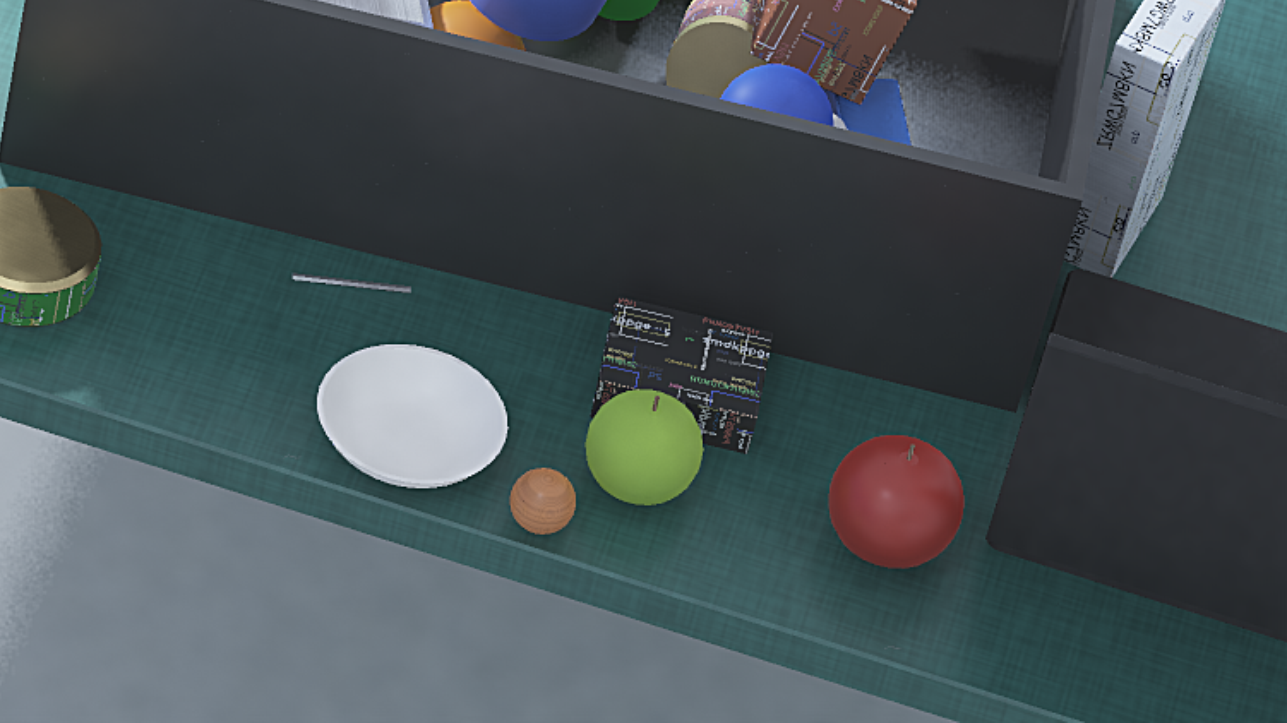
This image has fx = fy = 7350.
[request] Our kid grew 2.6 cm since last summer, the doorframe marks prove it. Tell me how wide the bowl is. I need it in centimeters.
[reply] 10
